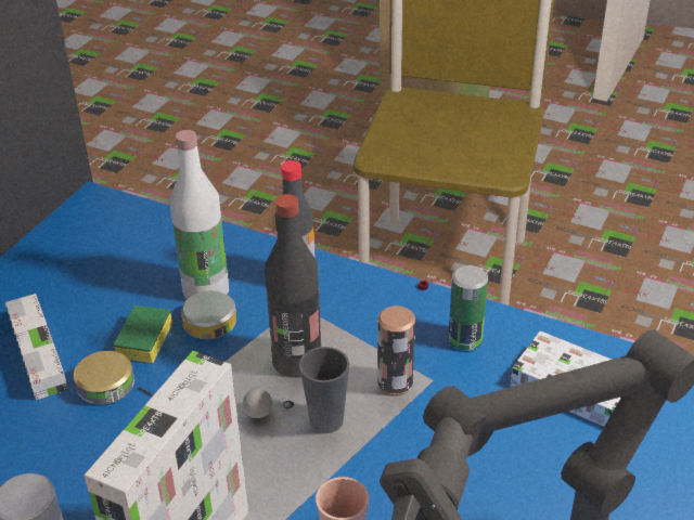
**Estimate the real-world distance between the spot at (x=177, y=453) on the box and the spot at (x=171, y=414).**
4.3 cm.

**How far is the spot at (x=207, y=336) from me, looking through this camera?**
167.1 cm.

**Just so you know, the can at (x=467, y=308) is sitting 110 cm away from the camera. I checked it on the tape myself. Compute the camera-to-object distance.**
110 cm.

